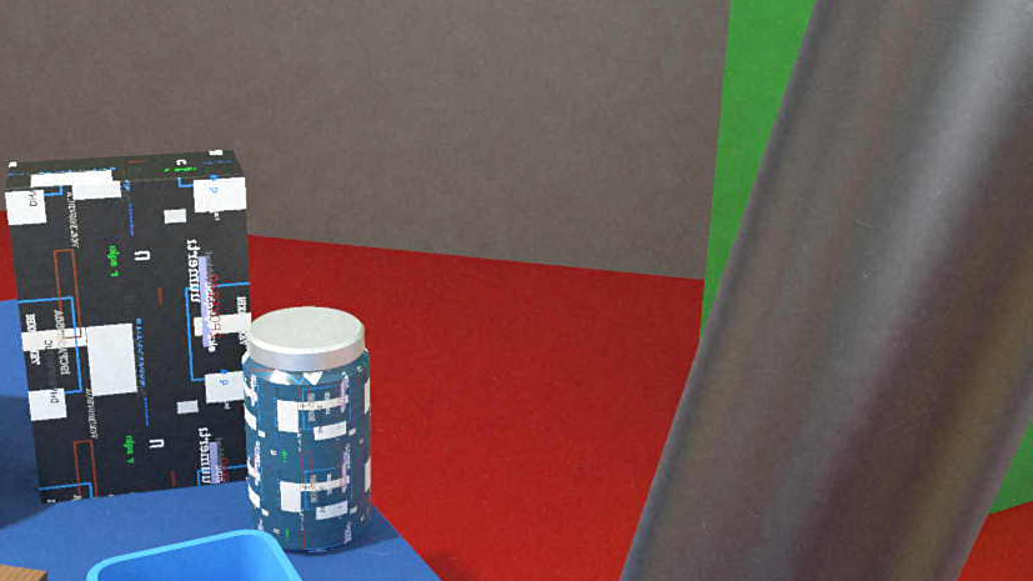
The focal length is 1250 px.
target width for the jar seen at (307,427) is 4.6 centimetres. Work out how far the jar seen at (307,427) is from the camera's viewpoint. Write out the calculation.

Physical size: about 7.2 cm
Opposite edges: (246, 430), (368, 428)
Size in the image = sqrt((368 - 246)^2 + (430 - 428)^2) = 122 px
Depth = focal length * physical size / size in the image = 1250 * 7.2 / 122 = 73.8 cm
